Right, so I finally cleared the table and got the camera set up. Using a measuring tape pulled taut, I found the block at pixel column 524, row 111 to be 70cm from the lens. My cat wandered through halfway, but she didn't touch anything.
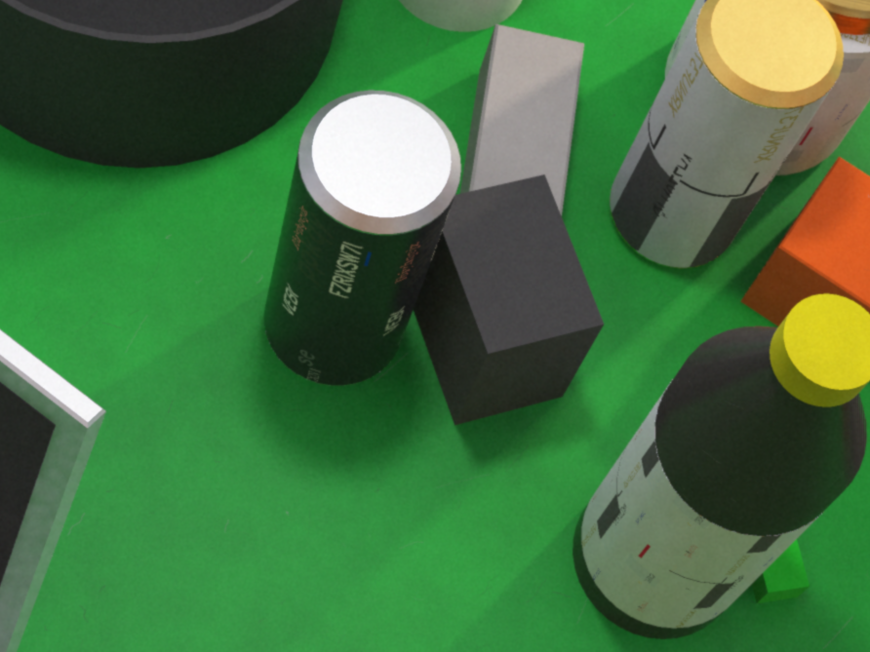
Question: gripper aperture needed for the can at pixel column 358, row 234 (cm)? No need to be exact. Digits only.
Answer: 4

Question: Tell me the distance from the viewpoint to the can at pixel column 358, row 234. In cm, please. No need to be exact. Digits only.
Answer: 58

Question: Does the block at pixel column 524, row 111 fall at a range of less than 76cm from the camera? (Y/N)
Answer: Y

